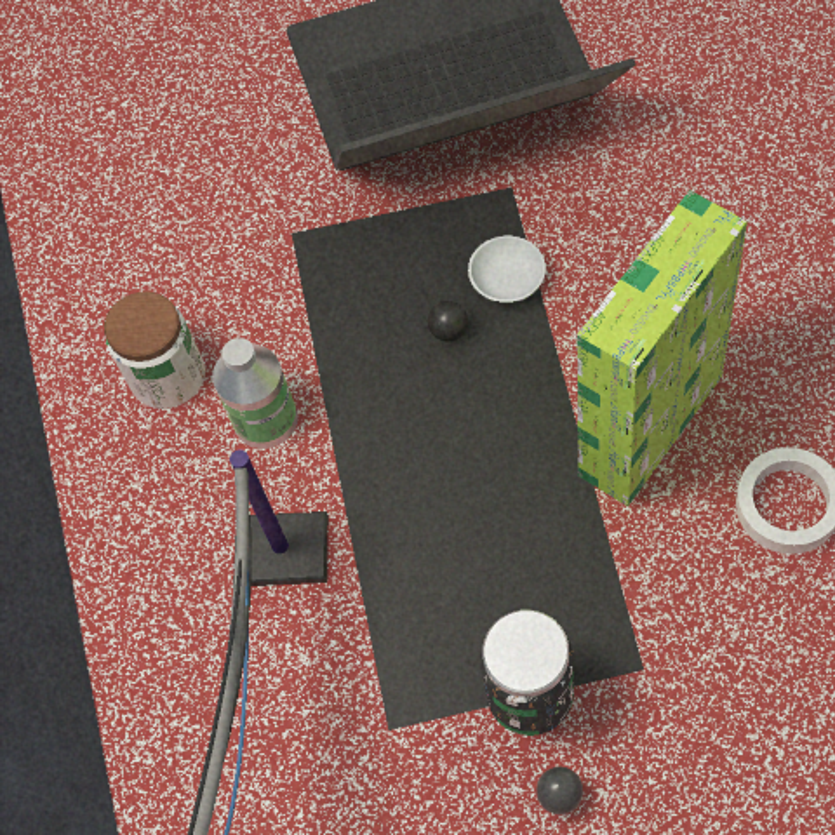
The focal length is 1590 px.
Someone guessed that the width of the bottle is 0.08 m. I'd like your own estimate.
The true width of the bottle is 0.06 m.
